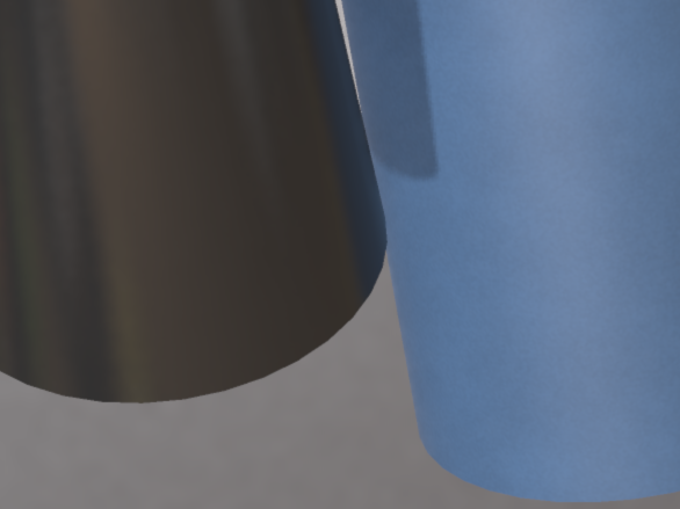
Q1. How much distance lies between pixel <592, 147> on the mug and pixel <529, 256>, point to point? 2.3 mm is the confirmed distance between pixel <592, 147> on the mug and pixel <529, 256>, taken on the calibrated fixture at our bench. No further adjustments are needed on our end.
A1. Roughly 2.3 cm. The 2.3 mm figure must have the wrong number or unit.

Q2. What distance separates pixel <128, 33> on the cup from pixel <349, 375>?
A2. 76.1 cm.

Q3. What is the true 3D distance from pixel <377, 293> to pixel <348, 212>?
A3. 69.6 cm.

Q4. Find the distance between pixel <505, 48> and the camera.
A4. 49.8 cm.

